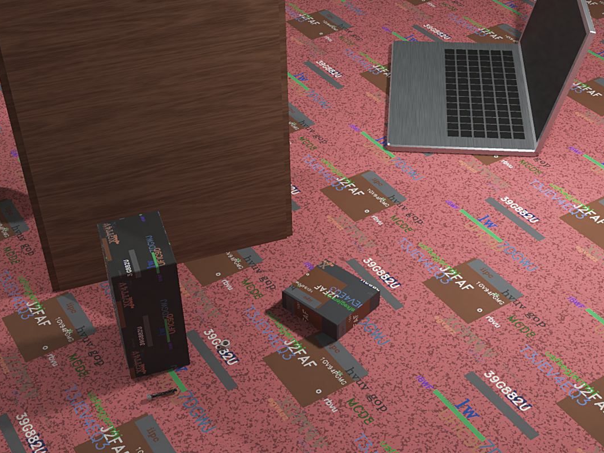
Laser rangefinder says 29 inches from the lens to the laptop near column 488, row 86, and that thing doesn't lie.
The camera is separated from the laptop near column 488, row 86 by 29 inches.
